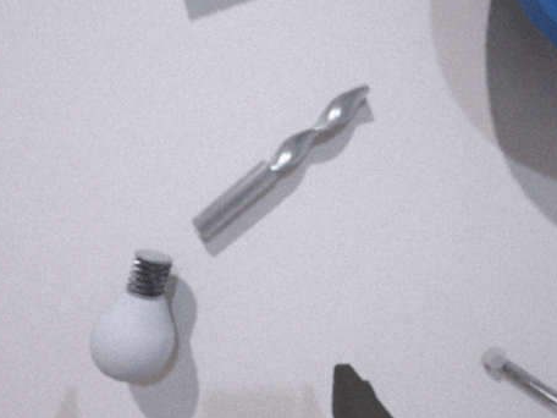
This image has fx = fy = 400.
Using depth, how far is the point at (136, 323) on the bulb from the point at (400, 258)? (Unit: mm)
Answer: 116 millimetres
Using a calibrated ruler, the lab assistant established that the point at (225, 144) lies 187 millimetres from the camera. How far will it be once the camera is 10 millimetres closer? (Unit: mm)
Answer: 177 millimetres
